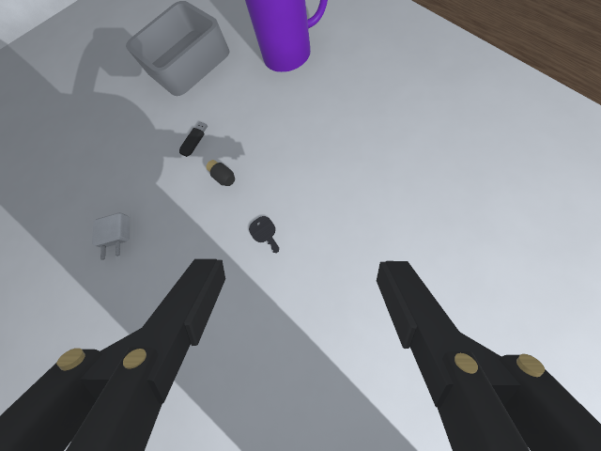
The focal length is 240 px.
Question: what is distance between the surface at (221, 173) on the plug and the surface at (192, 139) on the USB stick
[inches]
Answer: About 3.2 in.

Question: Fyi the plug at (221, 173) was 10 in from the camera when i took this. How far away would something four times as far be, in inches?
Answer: 40 in.

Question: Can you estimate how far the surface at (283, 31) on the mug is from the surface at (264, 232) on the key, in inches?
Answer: About 8.9 in.

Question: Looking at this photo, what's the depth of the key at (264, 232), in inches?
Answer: About 9.6 in.

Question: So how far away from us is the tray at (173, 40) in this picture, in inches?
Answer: About 13.9 in.

